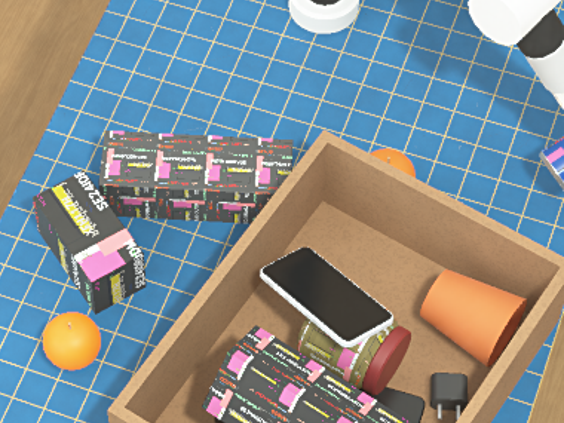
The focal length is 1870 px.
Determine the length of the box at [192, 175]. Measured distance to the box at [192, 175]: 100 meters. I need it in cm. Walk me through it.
100 meters can't be right, so I'll go by the picture.
Distance from the camera ≈ 203.9 cm
Endpoints: (100, 173), (283, 182)
Span in pixels = √((283 - 100)² + (182 - 173)²) = 183 px
Physical span = distance from the camera · span in pixels / focal length = 203.9 · 183 / 1870 = 20.0 cm
